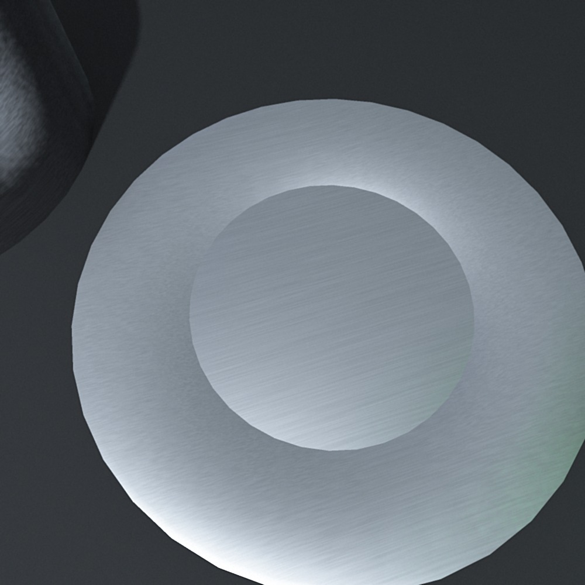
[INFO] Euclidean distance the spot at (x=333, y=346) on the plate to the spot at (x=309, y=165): 3.8 inches
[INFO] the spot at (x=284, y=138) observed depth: 9.6 inches
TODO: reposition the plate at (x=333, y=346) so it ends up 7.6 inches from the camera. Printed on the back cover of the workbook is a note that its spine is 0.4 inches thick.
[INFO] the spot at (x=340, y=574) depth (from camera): 6.4 inches
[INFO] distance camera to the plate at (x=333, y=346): 8.1 inches
